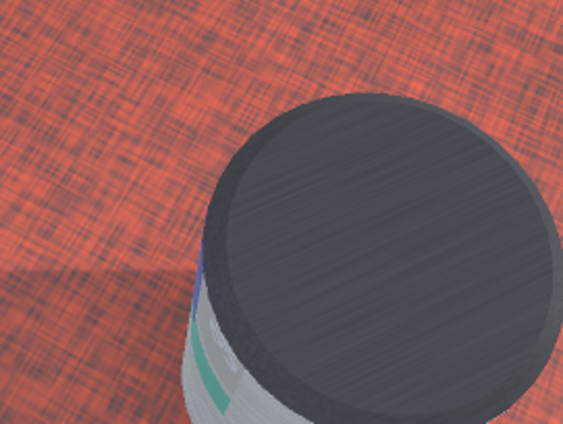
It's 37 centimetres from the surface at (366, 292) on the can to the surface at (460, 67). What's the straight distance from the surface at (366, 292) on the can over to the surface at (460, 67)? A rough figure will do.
37 centimetres.
